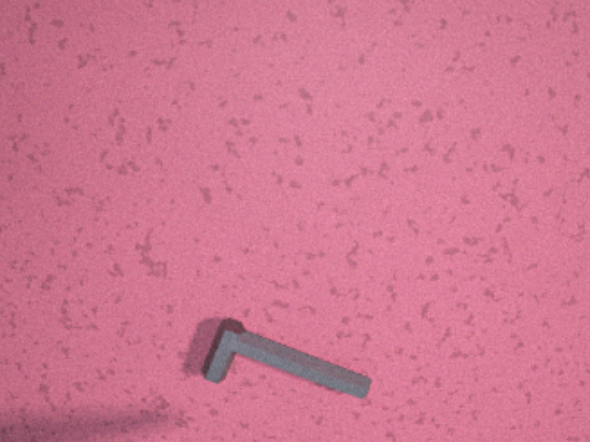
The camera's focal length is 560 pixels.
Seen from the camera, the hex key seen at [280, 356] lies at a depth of 142mm.
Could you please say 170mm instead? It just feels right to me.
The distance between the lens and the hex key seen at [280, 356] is 142mm.
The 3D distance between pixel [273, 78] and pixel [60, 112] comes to 52mm.
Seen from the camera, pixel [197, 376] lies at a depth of 153mm.
